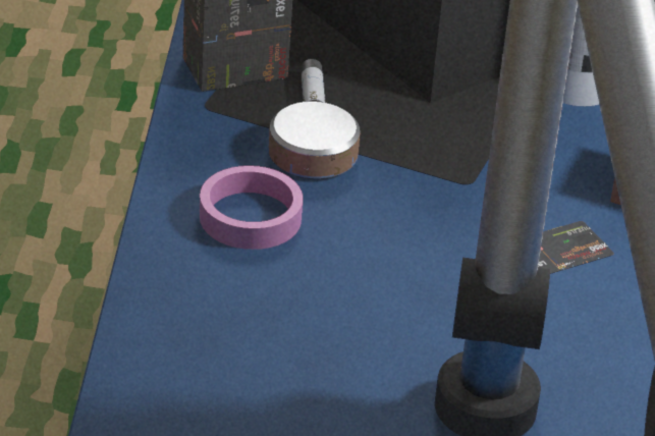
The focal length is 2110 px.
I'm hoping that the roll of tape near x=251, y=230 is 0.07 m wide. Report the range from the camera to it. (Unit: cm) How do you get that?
Physical span: about 9.2 cm
Edges: (200, 207), (302, 207)
Apparent span = 302 - 200 = 102 px
Distance = focal length * physical span / apparent span = 2110 * 9.2 / 102 = 190.3 cm
